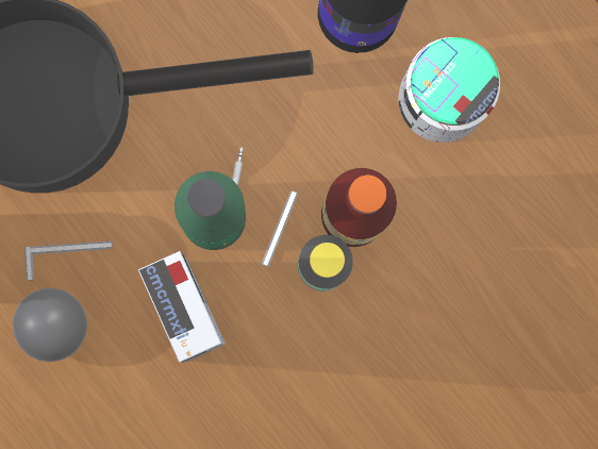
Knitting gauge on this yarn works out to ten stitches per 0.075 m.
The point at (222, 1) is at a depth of 1.7 m.
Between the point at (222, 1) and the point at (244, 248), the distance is 0.2 m.
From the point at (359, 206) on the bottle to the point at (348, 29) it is 0.2 m.
